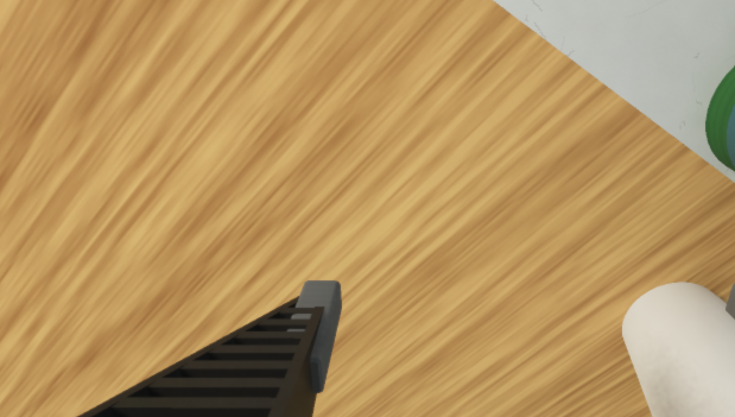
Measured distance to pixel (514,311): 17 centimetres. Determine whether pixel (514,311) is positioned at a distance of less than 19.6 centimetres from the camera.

yes

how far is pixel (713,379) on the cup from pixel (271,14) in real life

14.9 centimetres

